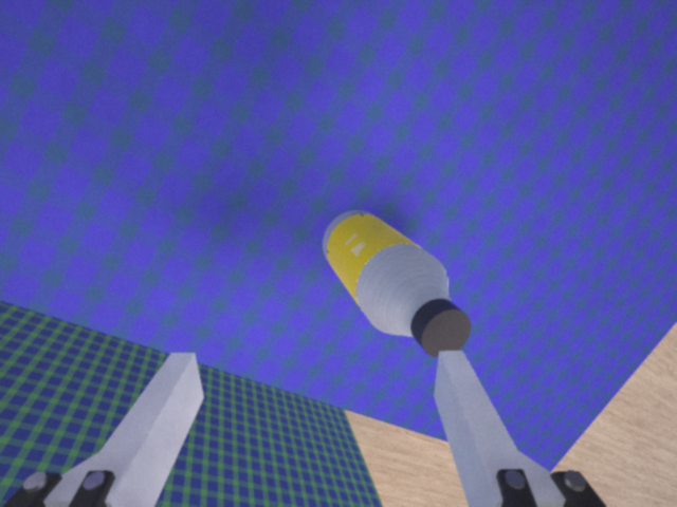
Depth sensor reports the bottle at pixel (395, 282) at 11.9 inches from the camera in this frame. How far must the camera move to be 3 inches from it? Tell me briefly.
That comes to 8.9 inches.
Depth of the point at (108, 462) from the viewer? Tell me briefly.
The camera is 5.5 inches from the point at (108, 462).
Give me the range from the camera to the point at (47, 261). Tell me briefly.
That's 14.8 inches.
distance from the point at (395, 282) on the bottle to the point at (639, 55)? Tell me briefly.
I get 19.4 inches.
